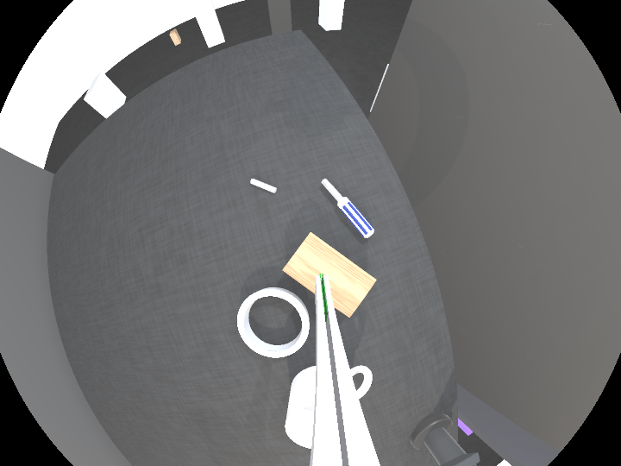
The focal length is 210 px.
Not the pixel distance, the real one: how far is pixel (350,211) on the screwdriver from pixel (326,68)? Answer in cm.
31.9 cm
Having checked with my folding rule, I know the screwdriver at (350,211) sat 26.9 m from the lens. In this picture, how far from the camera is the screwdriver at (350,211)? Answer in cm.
I think there's been a mix-up: it looks like 26.9 cm, not 26.9 m.
